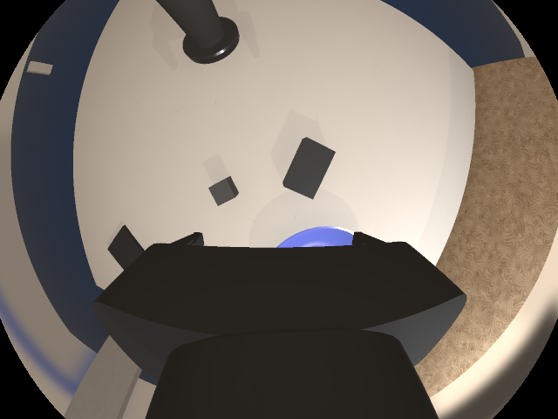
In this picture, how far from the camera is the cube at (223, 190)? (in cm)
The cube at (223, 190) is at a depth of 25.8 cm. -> 25.8 cm.
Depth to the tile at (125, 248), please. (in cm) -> Approximately 30.6 cm.
